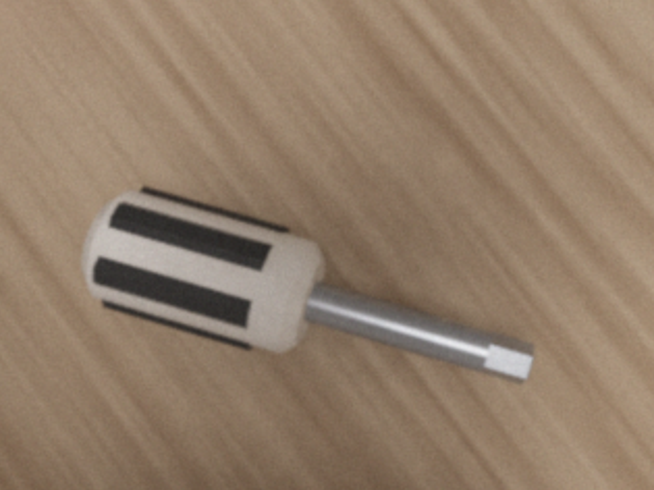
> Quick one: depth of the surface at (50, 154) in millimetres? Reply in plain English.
The camera is 191 mm from the surface at (50, 154).
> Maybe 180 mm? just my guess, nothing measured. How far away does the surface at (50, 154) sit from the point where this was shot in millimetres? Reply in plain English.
The depth is 191 mm.
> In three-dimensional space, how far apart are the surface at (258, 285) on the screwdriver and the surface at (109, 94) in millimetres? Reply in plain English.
The distance is about 69 mm.
